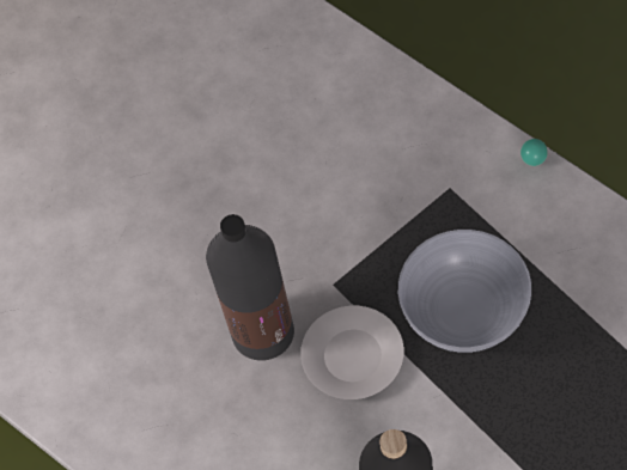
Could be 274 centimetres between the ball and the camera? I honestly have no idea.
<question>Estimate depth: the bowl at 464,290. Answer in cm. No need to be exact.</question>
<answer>215 centimetres</answer>
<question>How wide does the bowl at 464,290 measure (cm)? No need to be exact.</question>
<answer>18 centimetres</answer>
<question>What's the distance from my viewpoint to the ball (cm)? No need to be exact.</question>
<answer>221 centimetres</answer>
